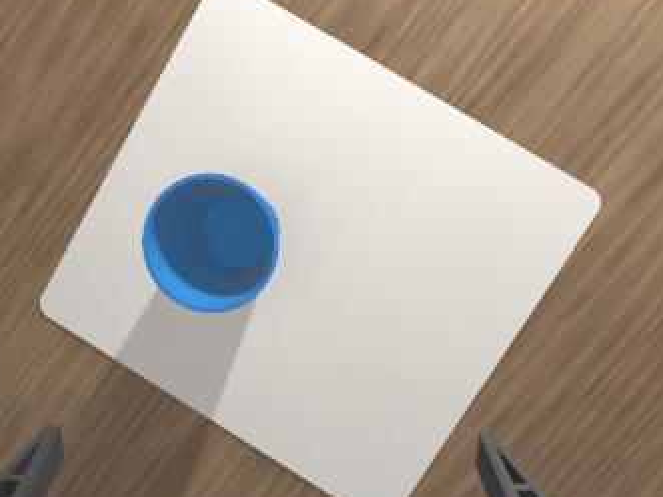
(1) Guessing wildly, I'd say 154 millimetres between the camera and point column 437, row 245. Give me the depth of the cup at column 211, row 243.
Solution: 501 millimetres
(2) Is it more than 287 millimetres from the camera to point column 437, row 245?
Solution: yes
